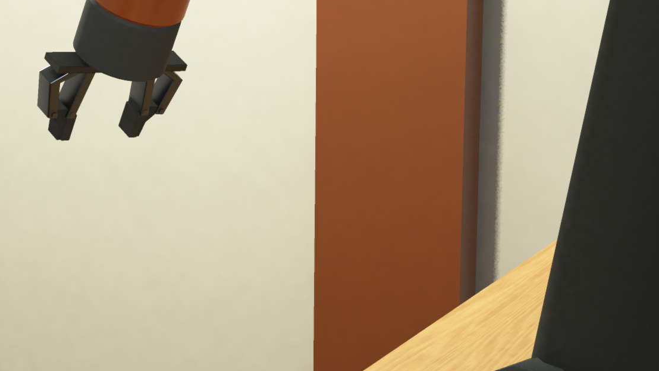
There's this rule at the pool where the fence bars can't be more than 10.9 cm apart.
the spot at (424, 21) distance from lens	358.6 cm
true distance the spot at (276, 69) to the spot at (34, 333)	82.8 cm
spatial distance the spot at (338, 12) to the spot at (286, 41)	18 cm
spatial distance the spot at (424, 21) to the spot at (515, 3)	18 cm
